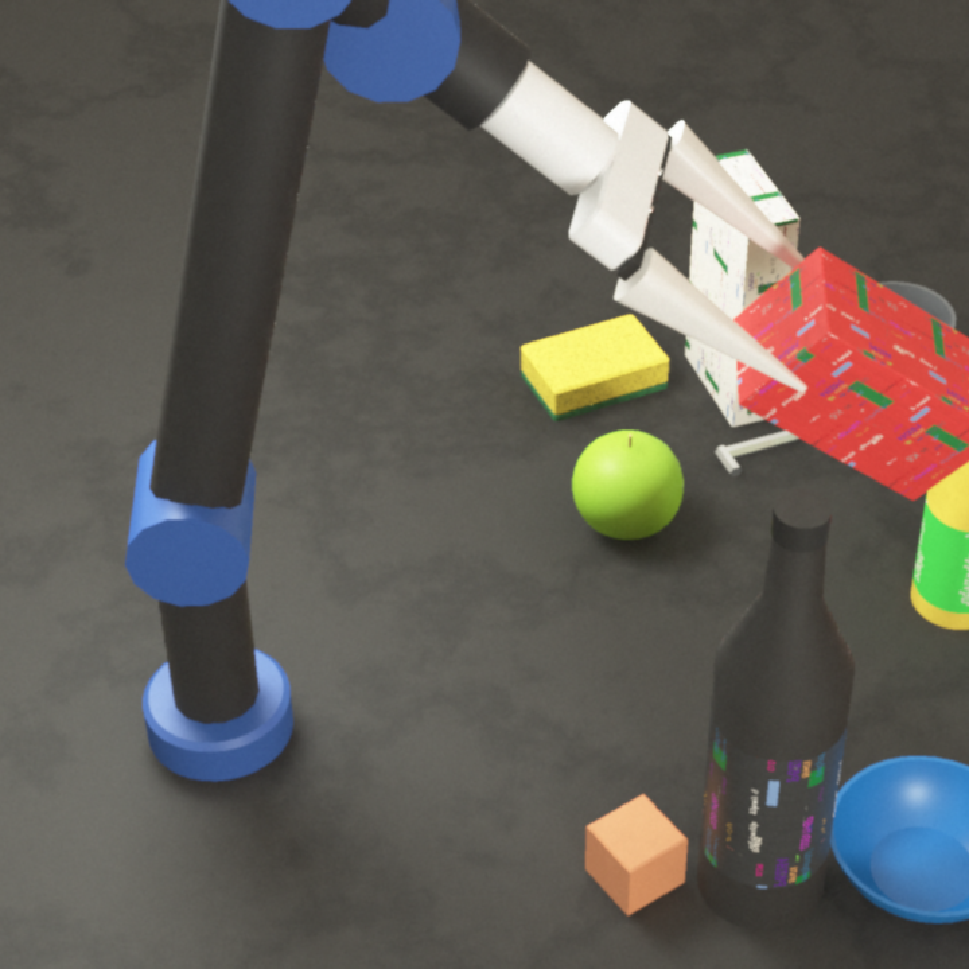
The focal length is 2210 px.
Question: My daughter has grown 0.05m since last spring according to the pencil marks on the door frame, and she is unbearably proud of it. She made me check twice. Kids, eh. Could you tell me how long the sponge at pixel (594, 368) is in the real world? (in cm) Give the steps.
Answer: Distance from the camera ≈ 163.7 cm
Opposite edges: (528, 387), (659, 347)
Span in the image = sqrt((659 - 528)^2 + (387 - 347)^2) = 137 px
Physical span = distance from the camera * span in the image / focal length = 163.7 * 137 / 2210 = 10.1 cm
